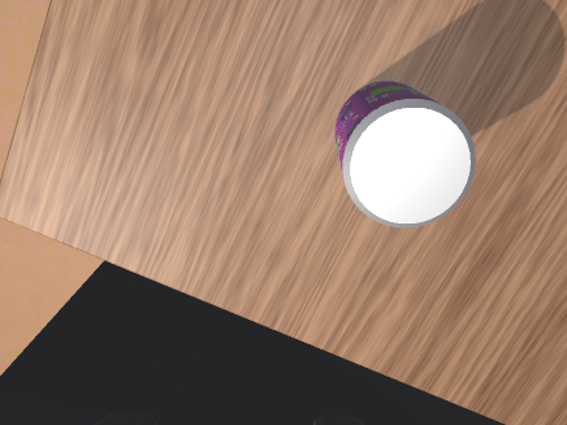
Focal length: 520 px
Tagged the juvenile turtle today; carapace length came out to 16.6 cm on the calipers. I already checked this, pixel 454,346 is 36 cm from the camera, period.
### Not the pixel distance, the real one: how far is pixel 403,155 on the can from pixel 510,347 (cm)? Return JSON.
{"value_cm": 20.8}

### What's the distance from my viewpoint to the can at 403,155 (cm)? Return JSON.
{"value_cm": 22.7}

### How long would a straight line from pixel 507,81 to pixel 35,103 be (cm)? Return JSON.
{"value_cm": 28.1}

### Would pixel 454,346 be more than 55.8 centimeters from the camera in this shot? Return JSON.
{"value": false}

